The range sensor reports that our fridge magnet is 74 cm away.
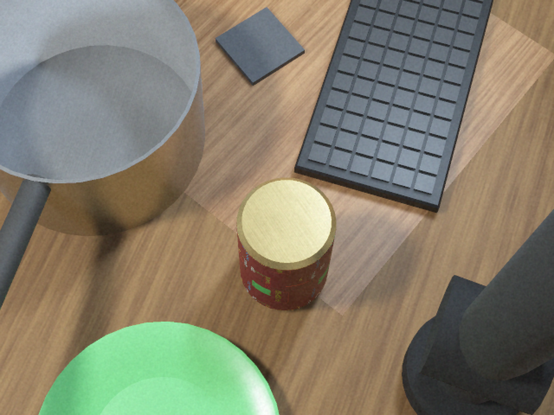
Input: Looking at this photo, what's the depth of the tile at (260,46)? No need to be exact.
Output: 85 cm, roughly.
